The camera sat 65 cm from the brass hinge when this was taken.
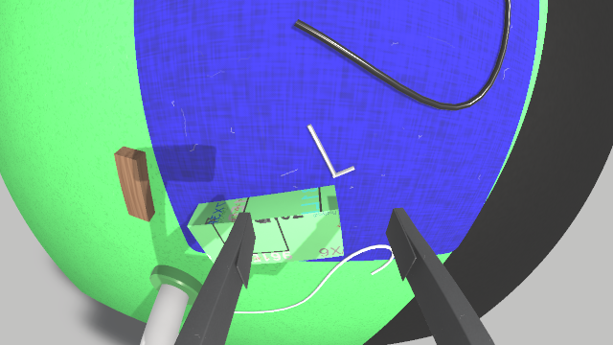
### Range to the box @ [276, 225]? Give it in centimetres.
16.8 cm

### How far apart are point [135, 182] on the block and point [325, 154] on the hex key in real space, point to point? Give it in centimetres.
17.3 cm

